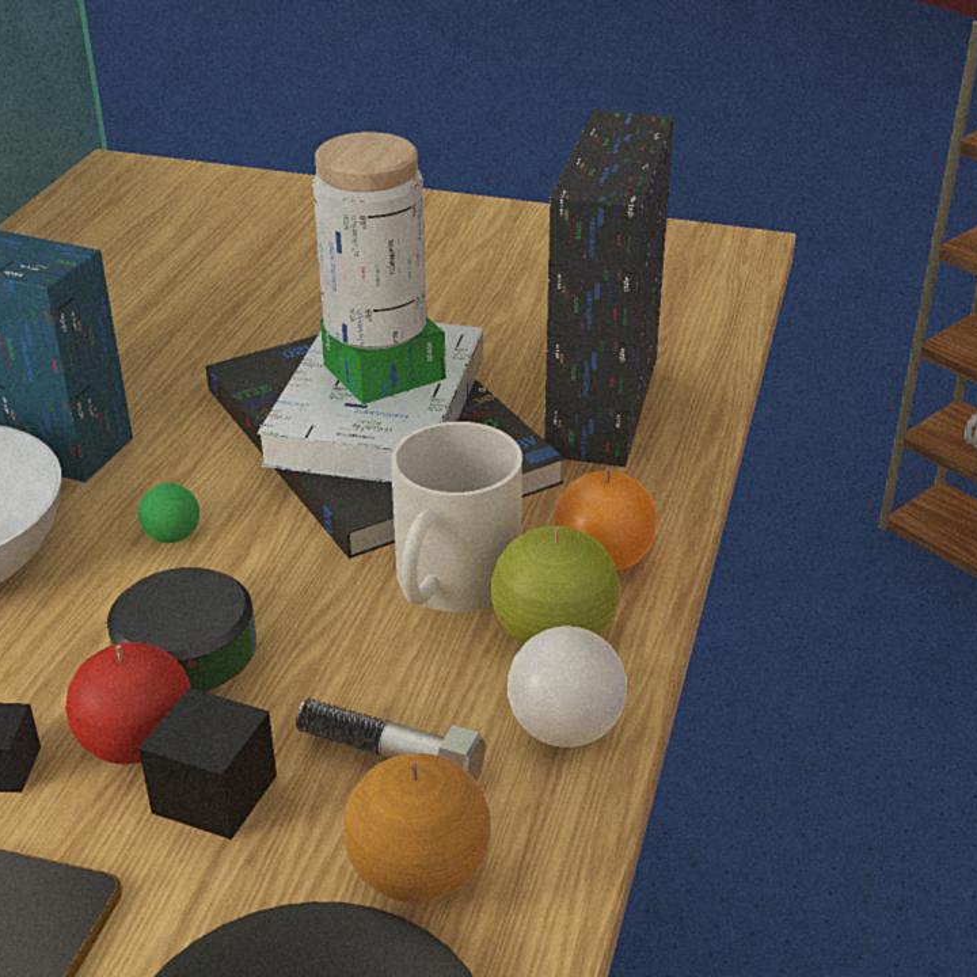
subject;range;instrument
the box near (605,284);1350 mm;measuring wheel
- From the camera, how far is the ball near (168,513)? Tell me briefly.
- Along the camera's viewing axis, the ball near (168,513) is 1322 mm out.
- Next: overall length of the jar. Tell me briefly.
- The longest visible dimension of the jar is 196 mm.
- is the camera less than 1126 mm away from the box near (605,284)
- No
